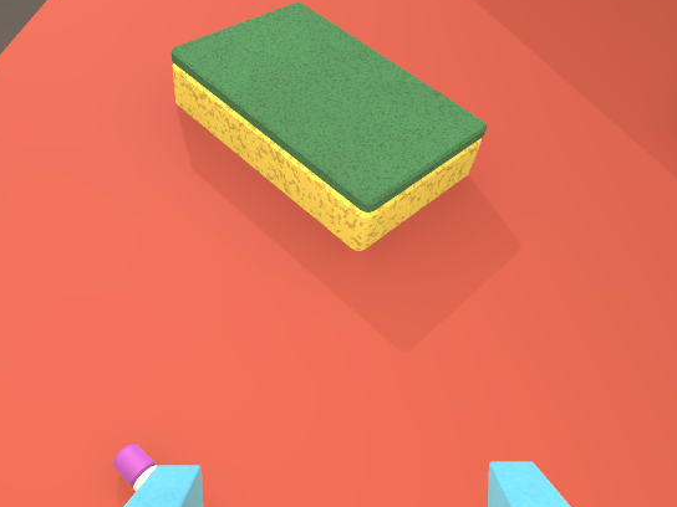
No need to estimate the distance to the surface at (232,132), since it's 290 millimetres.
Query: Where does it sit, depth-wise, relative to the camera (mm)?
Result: 290 millimetres
